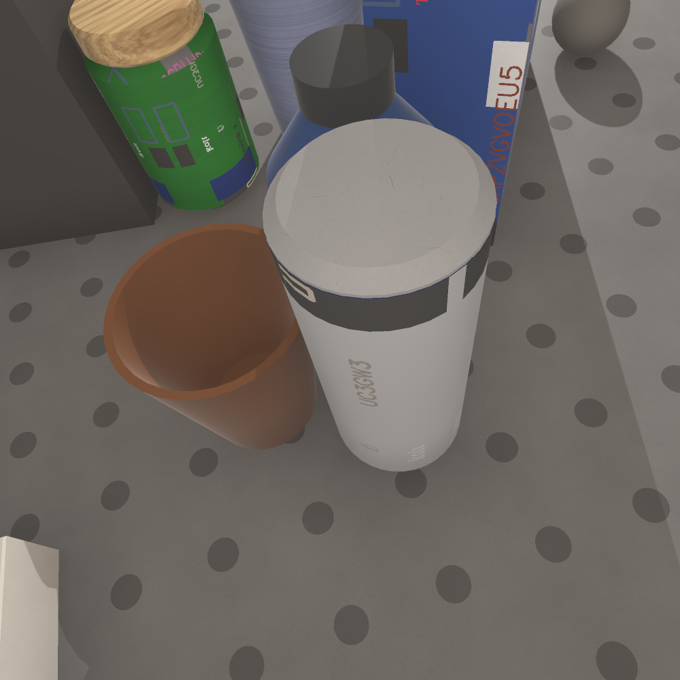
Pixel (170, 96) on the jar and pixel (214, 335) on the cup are 112 millimeters apart.
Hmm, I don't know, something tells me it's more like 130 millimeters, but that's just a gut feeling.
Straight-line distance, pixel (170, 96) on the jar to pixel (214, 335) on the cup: 112 millimeters.
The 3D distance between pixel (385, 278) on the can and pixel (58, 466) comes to 205 millimeters.
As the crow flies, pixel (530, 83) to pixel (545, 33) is 52 millimeters.
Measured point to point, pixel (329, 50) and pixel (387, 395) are 101 millimeters apart.
